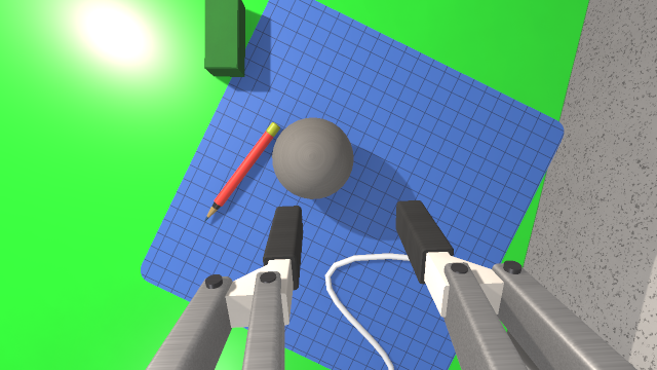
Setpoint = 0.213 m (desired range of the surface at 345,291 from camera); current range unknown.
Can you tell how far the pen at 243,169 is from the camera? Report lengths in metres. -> 0.302
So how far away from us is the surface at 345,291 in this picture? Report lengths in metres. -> 0.314
